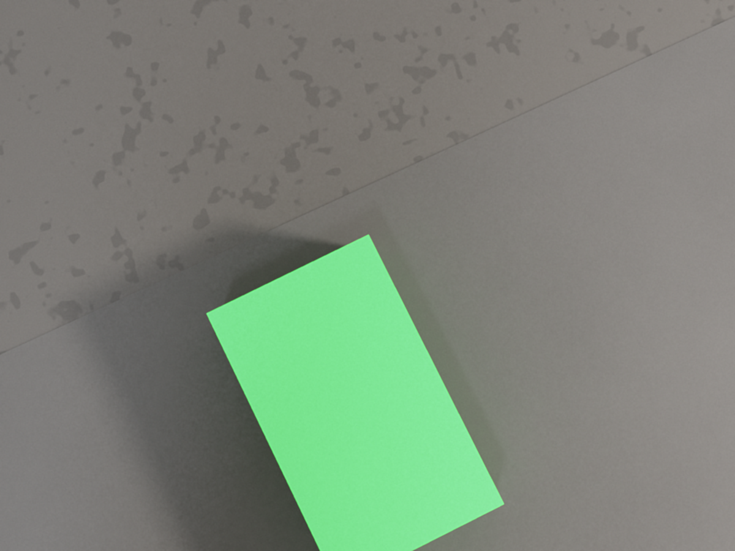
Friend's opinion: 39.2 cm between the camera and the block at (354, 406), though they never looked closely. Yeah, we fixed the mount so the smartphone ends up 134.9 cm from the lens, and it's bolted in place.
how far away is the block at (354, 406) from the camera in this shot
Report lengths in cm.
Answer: The z-distance from the camera to the block at (354, 406) is 28.6 cm.
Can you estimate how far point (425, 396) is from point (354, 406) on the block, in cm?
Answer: In the real scene, point (354, 406) on the block and point (425, 396) are separated by 1.6 cm, point to point.
